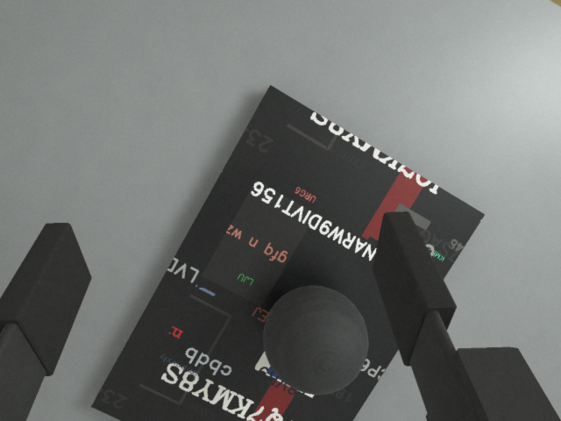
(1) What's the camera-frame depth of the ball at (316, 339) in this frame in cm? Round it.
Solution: 20
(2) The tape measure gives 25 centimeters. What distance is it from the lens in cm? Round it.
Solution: 25
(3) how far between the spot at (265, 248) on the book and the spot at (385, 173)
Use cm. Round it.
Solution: 11
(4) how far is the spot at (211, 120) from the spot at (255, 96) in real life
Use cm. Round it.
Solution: 4
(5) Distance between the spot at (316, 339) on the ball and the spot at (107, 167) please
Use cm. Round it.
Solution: 19
